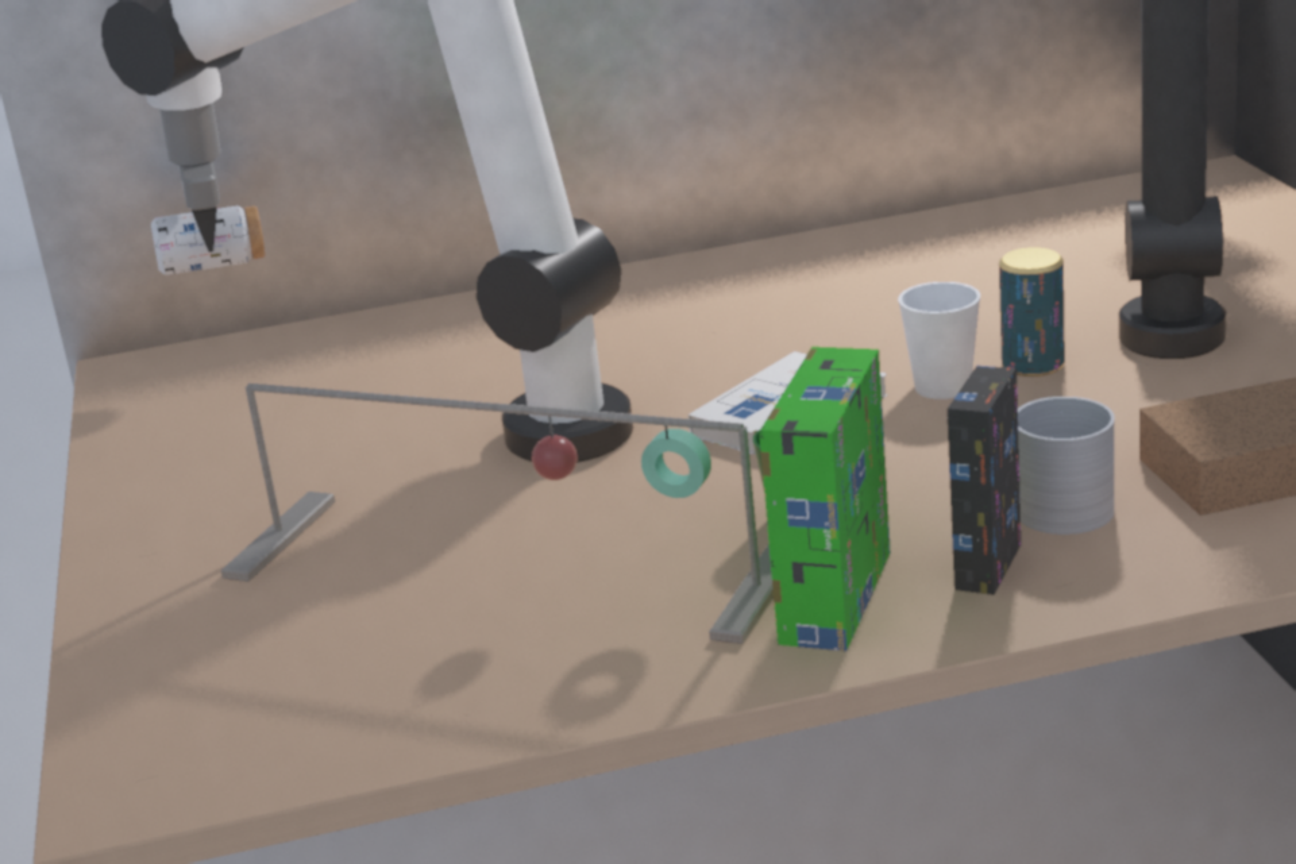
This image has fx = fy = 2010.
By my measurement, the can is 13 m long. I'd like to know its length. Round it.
I think there's been a mix-up: it looks like 13 cm, not 13 m.
